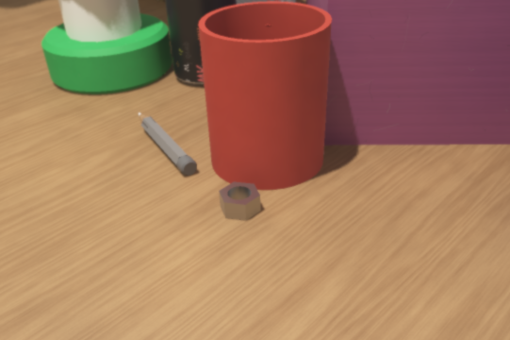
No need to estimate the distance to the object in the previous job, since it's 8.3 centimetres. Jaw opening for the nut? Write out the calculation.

Distance from the camera ≈ 26.1 cm
Opposite edges: (219, 202), (260, 200)
Size in pixels = √((260 − 219)² + (202 − 200)²) = 41 px
Focal length ≈ 510 px
Physical size = distance from the camera × size in pixels / focal length = 26.1 × 41 / 510 = 2.1 cm
